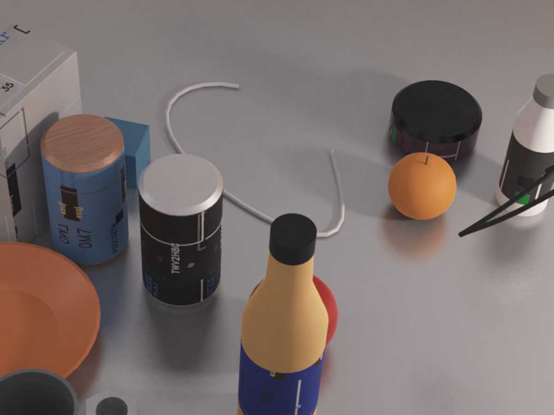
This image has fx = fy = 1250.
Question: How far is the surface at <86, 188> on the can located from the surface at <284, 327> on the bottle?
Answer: Approximately 24 cm

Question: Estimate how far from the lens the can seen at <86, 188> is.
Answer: Approximately 99.5 cm

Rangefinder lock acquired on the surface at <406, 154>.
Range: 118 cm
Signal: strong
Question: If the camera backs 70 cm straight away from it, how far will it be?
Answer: 188 cm

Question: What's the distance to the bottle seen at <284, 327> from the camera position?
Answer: Approximately 84.1 cm

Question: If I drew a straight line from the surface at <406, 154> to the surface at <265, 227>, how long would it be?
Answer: Approximately 16.4 cm

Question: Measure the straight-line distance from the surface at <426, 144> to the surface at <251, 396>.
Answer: Approximately 35.2 cm

